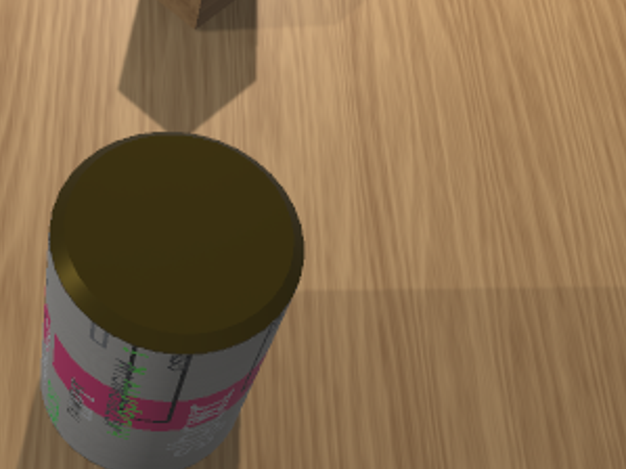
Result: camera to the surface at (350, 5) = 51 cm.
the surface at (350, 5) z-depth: 51 cm.
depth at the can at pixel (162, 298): 29.3 cm.
